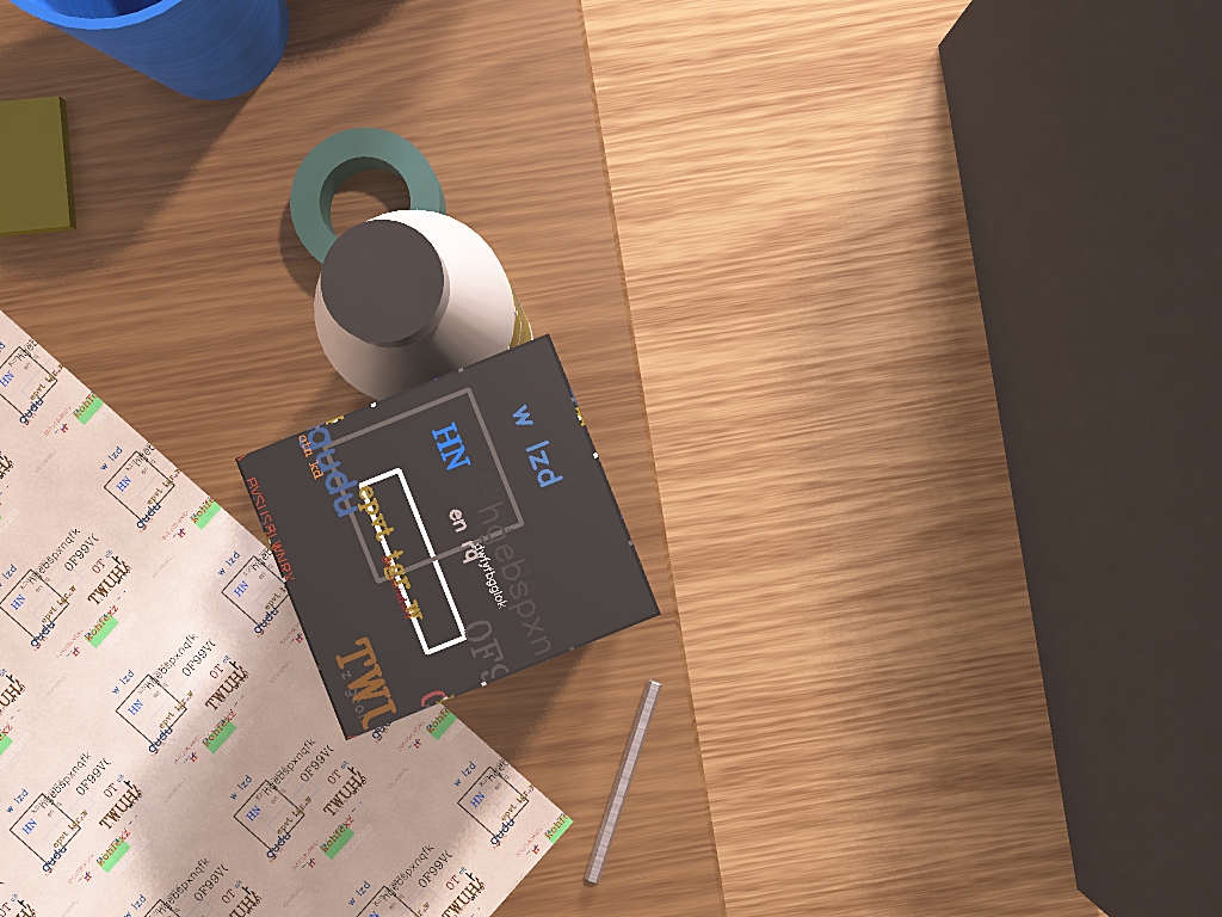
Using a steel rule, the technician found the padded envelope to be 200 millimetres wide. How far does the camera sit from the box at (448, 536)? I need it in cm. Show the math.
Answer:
Actual size ≈ 7.4 cm
Edges: (290, 599), (604, 473)
Apparent size = √((604 − 290)² + (599 − 473)²) = 338 px
Focal length ≈ 1380 px
Depth = focal length × actual size / apparent size = 1380 × 7.4 / 338 = 30.2 cm
